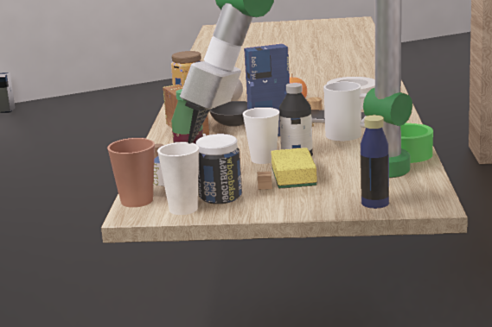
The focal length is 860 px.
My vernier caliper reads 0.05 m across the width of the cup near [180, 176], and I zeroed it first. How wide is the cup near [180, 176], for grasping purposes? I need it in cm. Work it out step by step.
True span = 5.0 cm (from the question)
Answer: 5.0 cm
